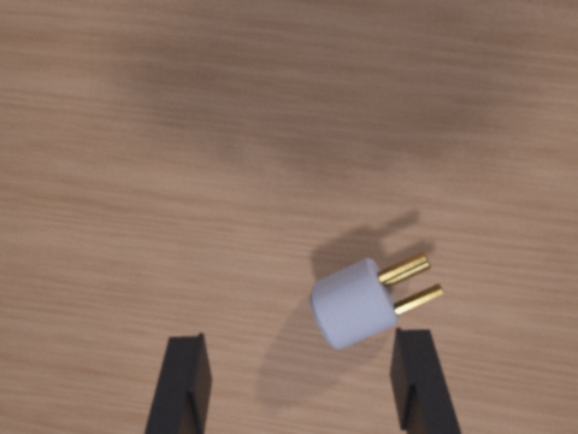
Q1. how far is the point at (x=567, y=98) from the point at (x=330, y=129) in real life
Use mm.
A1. Approximately 82 millimeters

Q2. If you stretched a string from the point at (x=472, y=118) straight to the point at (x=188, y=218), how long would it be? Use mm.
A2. Approximately 111 millimeters

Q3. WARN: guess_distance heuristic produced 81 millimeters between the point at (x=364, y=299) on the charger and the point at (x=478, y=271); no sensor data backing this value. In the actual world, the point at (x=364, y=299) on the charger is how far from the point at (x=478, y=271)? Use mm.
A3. Approximately 51 millimeters

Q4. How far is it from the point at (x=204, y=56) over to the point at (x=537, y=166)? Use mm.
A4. Approximately 125 millimeters

